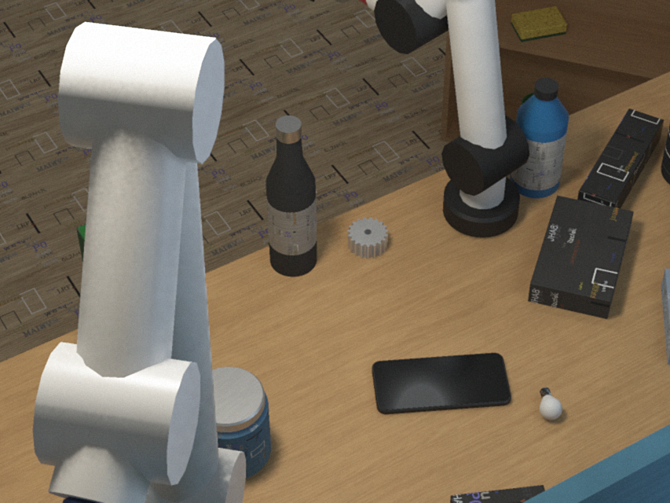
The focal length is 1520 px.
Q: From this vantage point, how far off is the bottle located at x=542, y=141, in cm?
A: Relative to the camera, the bottle located at x=542, y=141 sits at a depth of 193 centimeters.
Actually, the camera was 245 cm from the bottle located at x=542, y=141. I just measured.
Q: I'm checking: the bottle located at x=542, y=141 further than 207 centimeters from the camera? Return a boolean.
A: true
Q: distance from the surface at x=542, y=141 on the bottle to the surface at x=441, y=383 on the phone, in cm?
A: The Euclidean distance from the surface at x=542, y=141 on the bottle to the surface at x=441, y=383 on the phone measures 45 centimeters.
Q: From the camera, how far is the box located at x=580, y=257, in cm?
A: The distance from the camera to the box located at x=580, y=257 is 239 centimeters.
